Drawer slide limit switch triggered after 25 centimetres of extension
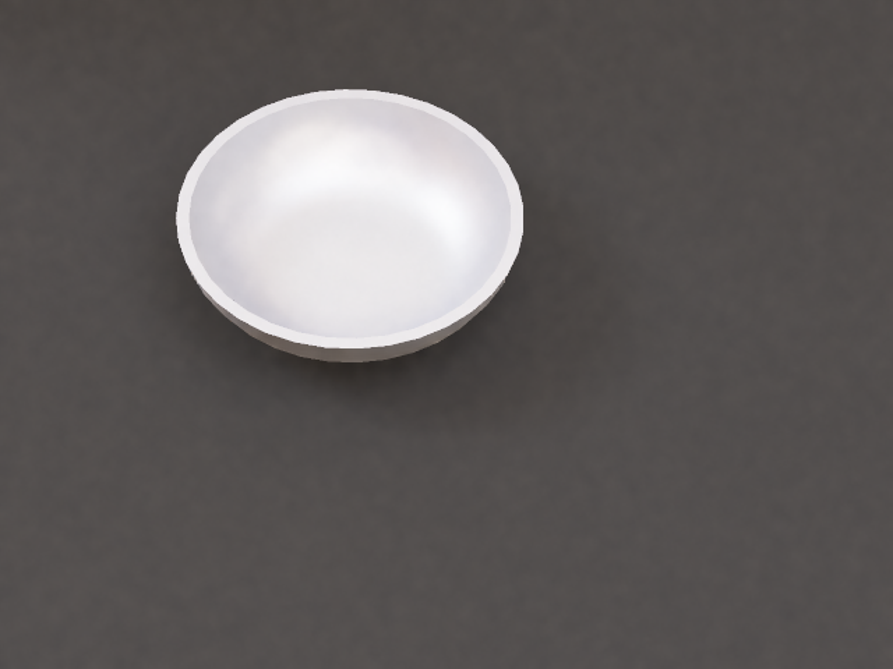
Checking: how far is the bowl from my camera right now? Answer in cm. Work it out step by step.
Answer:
Actual size ≈ 8.2 cm
Endpoints: (177, 225), (522, 225)
Size in the image = 522 - 177 = 345 px
Focal length ≈ 2170 px
Distance = focal length · actual size / size in the image = 2170 · 8.2 / 345 = 51.6 cm
